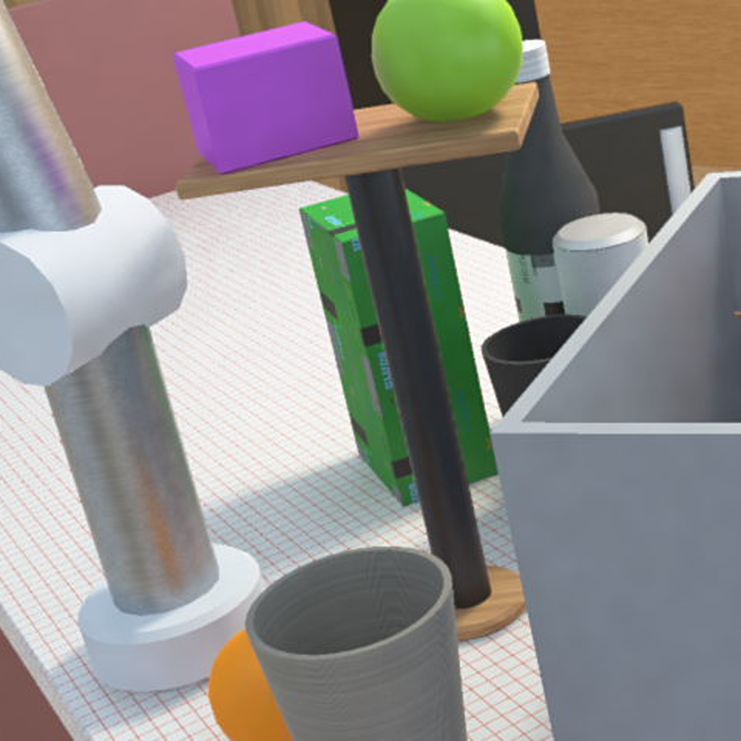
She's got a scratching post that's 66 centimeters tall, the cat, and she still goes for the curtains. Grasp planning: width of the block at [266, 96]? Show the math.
Depth ≈ 67.5 cm
Opposite edges: (188, 116), (345, 77)
Size in pixels = √((345 - 188)² + (116 - 77)²) = 162 px
Focal length ≈ 1580 px
Actual size = depth · size in pixels / focal length = 67.5 · 162 / 1580 = 6.9 cm
